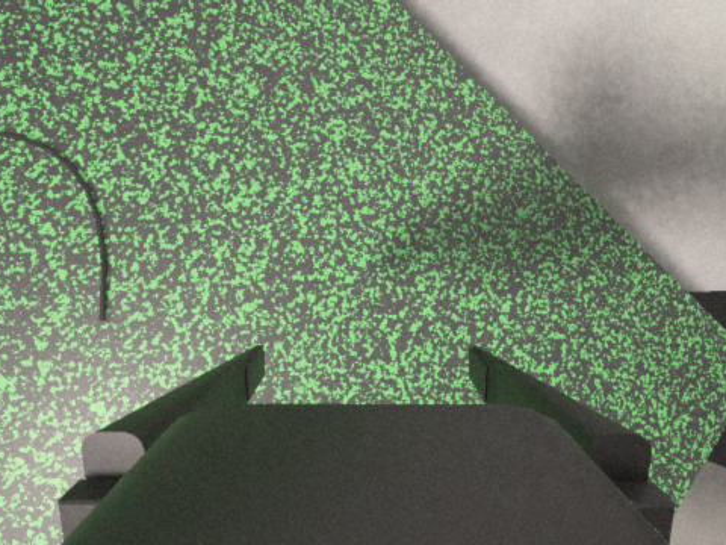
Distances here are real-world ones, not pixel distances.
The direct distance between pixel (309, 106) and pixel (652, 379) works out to 33.4 centimetres.
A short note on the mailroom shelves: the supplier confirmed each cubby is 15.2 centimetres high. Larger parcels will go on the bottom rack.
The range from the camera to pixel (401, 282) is 26.4 centimetres.
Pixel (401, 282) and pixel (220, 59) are 19.7 centimetres apart.
